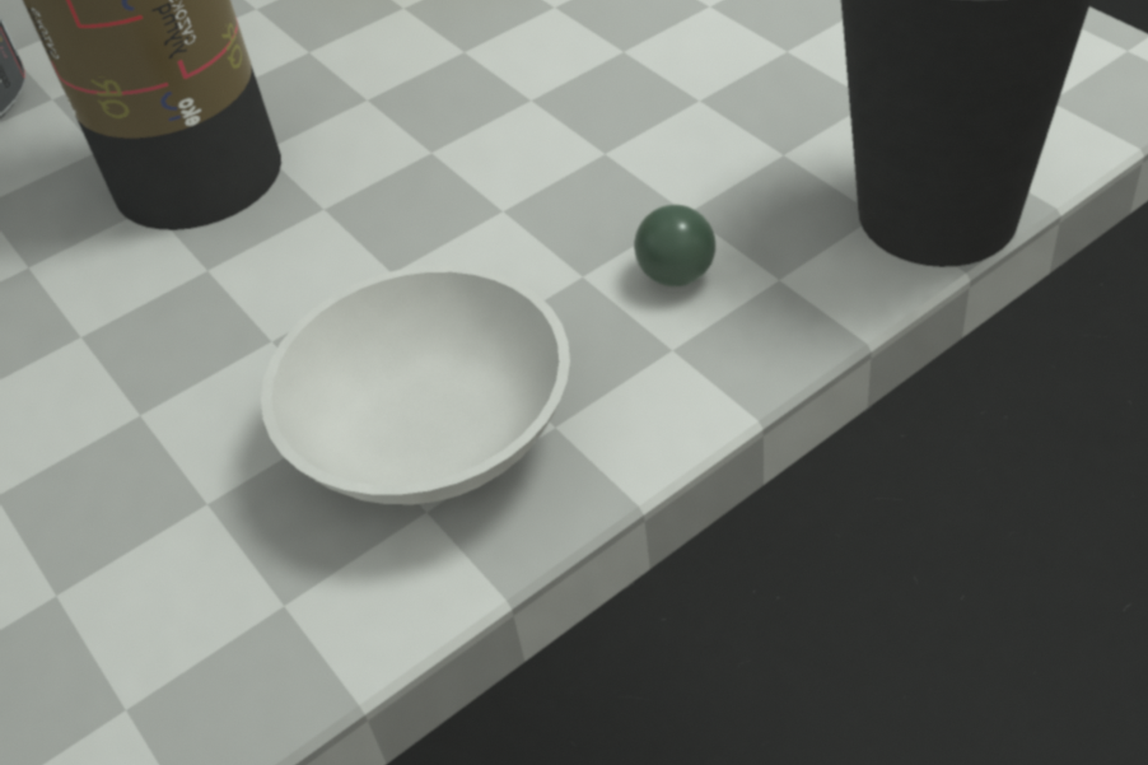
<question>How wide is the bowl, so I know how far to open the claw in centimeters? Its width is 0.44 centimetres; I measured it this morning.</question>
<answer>It looks closer to 8.4 centimetres, so I'd double-check that 0.44 centimetres.</answer>
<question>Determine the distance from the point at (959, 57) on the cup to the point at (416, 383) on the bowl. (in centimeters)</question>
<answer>18.1 centimetres</answer>
